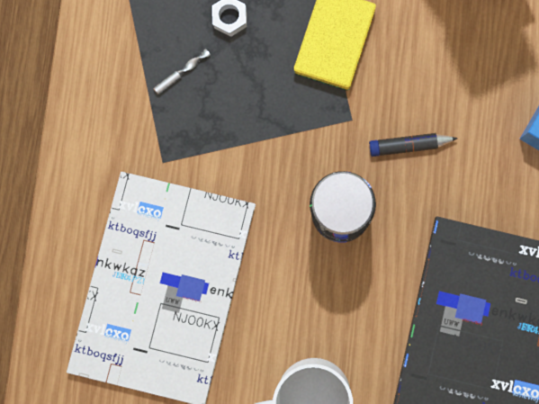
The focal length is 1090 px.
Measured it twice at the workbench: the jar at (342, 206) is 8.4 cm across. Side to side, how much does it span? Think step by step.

Real span: about 8.4 cm (from the question)
Answer: 8.4 cm
